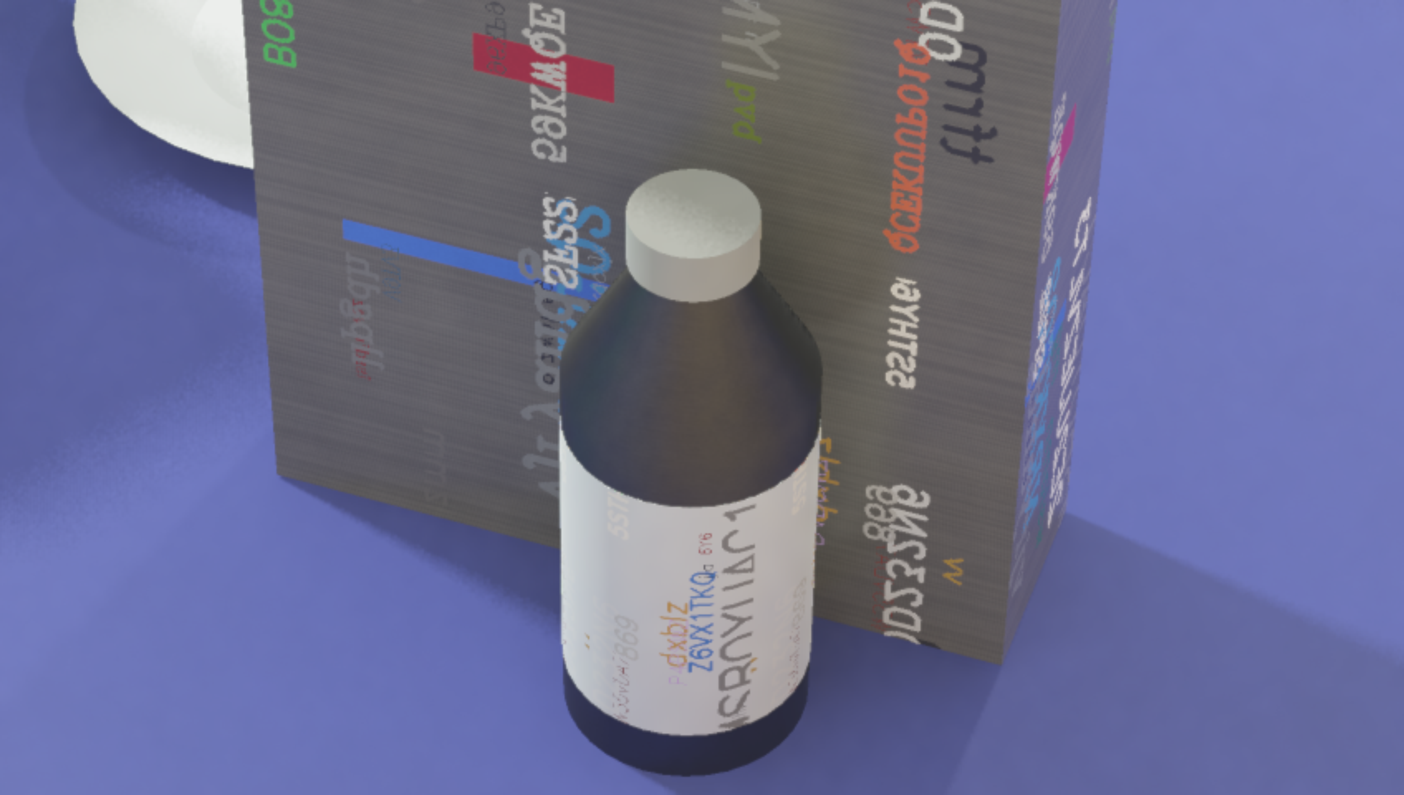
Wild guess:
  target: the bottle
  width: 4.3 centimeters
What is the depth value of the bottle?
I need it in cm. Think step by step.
Real size: about 5.9 cm
Edge pixels: (560, 472), (817, 472)
Size in pixels = 817 - 560 = 257 px
Focal length: about 4380 px
Distance from the camera = focal length * real size / size in pixels = 4380 * 5.9 / 257 = 100.6 cm
